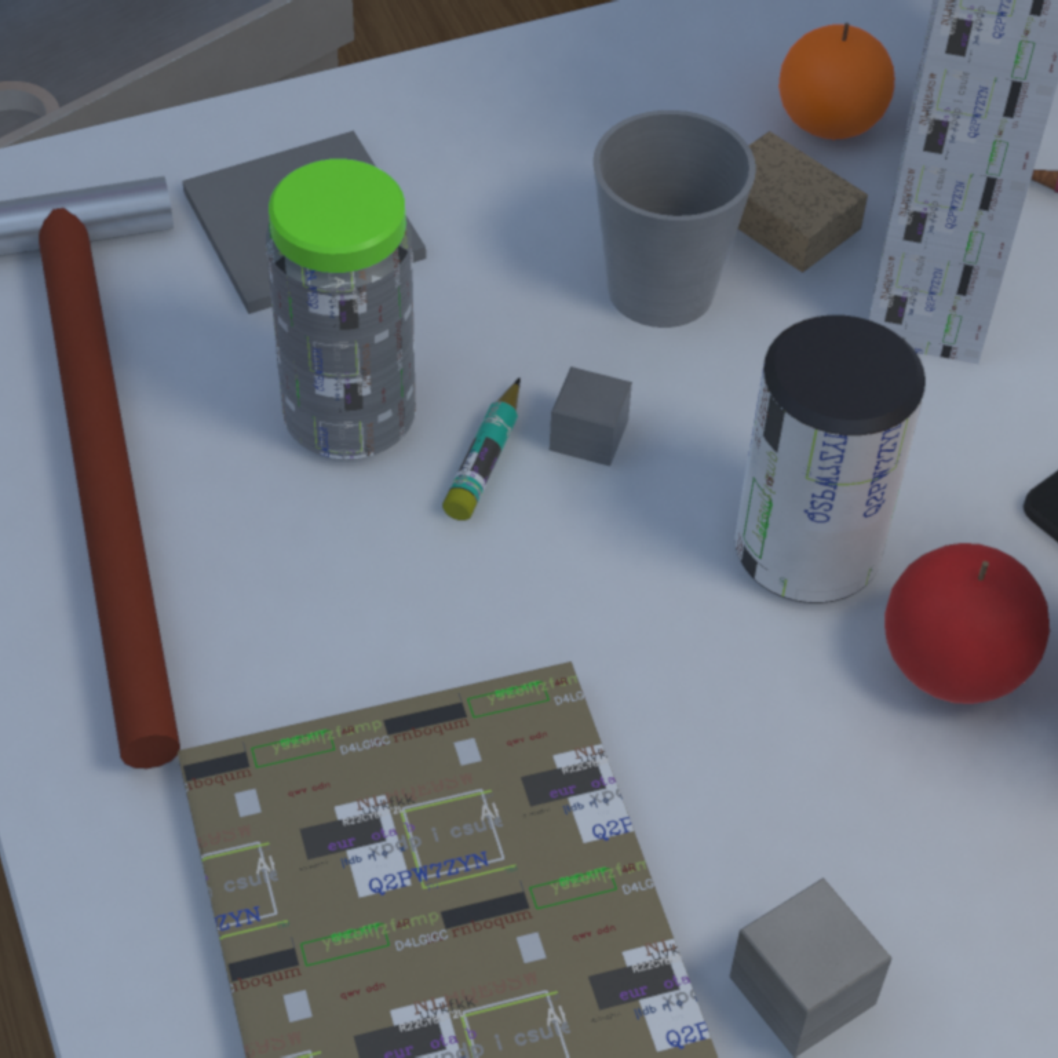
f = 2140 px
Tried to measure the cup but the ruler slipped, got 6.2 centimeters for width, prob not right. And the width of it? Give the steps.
Distance from the camera ≈ 99.7 cm
Opposite edges: (597, 194), (731, 239)
Apparent size = √((731 - 597)² + (239 - 194)²) = 141 px
Real size = distance from the camera × apparent size / focal length = 99.7 × 141 / 2140 = 6.6 cm
